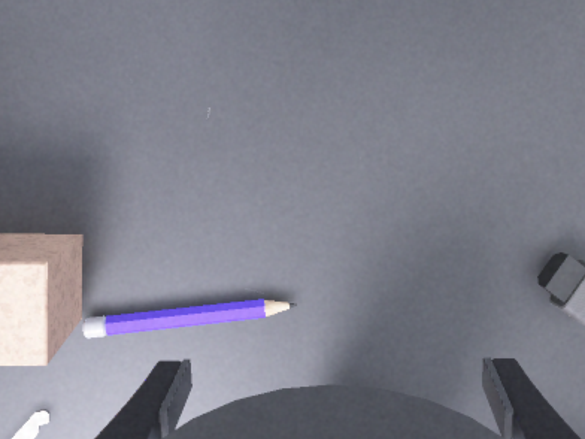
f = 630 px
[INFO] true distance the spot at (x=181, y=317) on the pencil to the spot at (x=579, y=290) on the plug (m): 0.18
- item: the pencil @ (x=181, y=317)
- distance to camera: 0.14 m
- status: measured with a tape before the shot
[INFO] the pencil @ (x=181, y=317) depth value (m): 0.14
